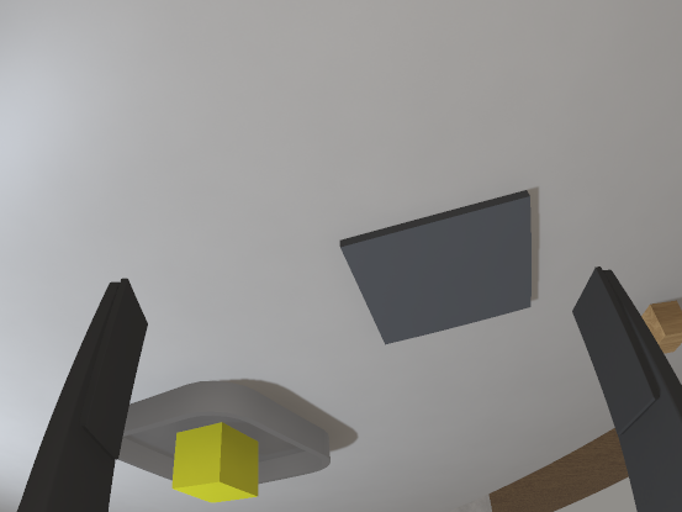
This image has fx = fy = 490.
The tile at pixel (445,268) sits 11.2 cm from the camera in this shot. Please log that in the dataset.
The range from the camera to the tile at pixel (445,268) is 11.2 cm.
